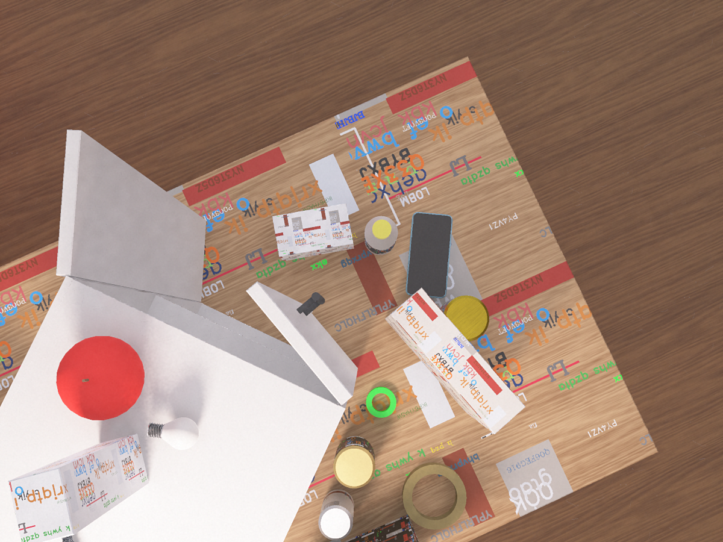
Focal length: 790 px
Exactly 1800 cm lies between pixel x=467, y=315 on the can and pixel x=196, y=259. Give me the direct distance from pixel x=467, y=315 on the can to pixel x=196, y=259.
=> Roughly 45.9 cm. The 1800 cm figure must have the wrong number or unit.
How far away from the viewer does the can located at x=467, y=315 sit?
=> 125.6 cm.
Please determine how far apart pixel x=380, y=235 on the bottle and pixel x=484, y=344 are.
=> 28.8 cm.
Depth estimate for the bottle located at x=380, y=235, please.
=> 123.5 cm.
